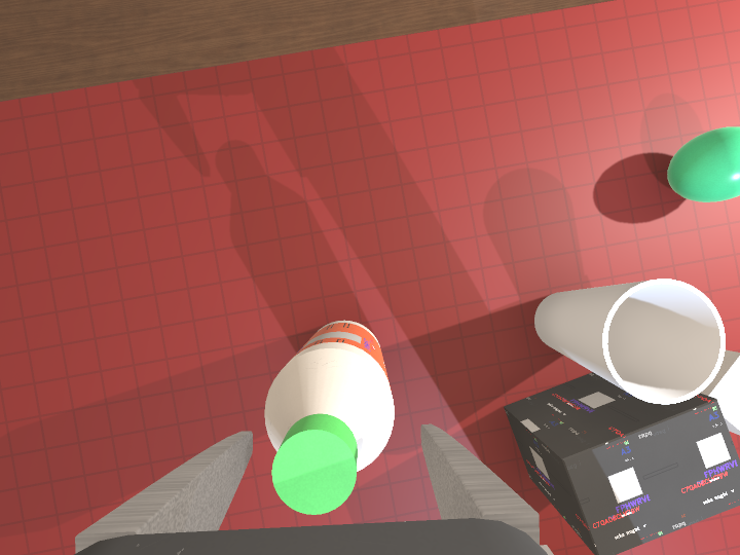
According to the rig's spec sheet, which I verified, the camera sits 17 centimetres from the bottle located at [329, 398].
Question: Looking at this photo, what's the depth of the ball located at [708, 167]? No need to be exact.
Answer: 30 centimetres

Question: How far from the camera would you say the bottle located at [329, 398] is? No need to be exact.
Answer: 17 centimetres

